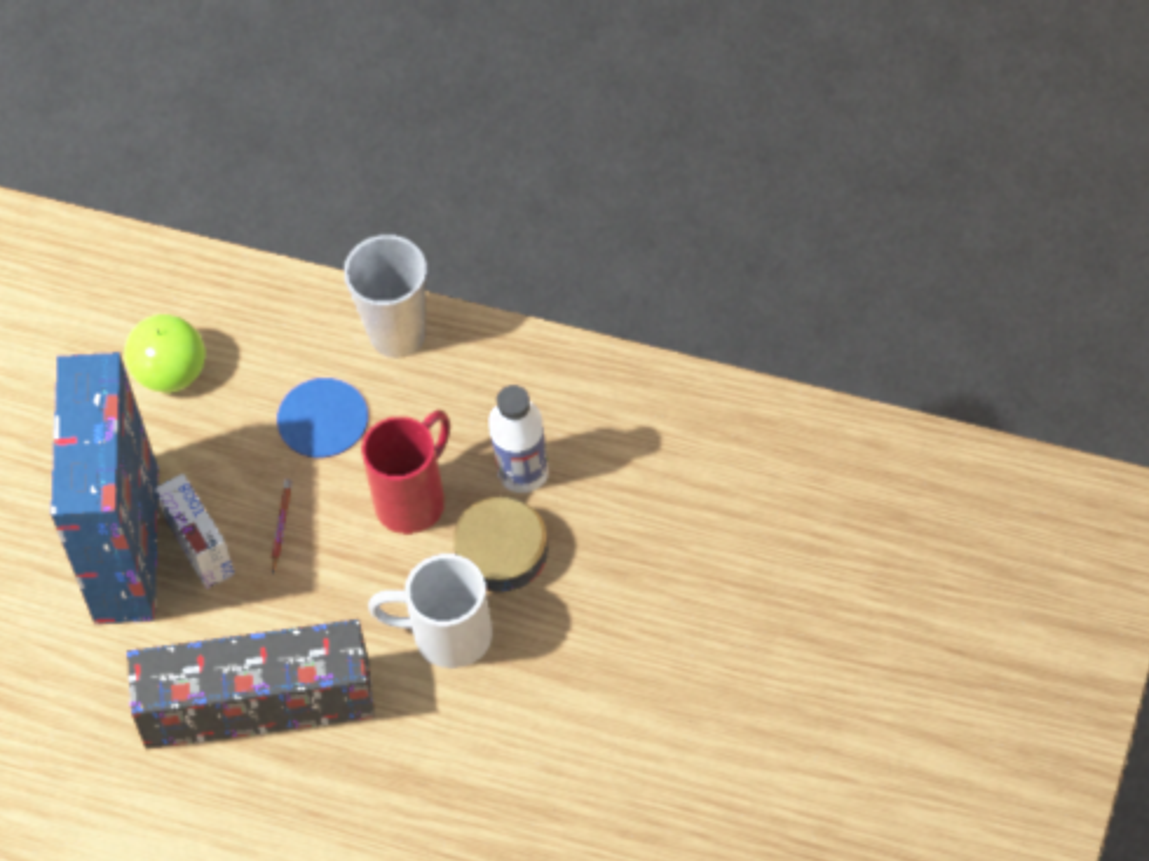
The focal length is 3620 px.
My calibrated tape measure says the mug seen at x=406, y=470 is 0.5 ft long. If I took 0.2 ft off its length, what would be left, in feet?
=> 0.3 ft.
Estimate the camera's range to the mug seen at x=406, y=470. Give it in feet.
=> 15.4 ft.
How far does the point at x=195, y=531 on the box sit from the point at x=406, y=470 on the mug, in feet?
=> 1 ft.
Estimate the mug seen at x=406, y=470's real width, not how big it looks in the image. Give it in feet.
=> 0.3 ft.
